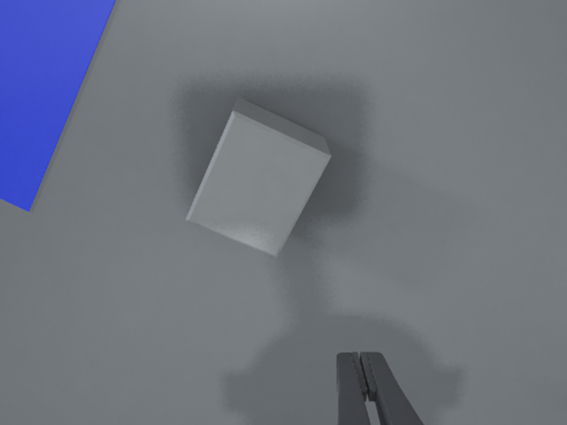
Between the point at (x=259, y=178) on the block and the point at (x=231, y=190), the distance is 0.8 cm.
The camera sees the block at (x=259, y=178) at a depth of 12.1 cm.
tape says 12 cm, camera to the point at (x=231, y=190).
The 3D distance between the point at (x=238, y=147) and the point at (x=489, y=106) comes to 7.3 cm.
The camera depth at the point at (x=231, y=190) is 12 cm.
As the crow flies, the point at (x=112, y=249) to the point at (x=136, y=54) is 6.1 cm.
